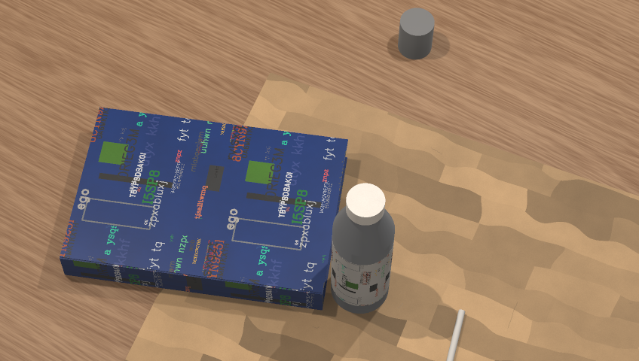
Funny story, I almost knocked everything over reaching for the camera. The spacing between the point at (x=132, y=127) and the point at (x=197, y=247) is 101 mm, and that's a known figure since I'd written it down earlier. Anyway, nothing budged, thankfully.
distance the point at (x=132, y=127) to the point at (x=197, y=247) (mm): 101
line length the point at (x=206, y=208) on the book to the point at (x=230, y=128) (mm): 63
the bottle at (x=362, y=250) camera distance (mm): 865
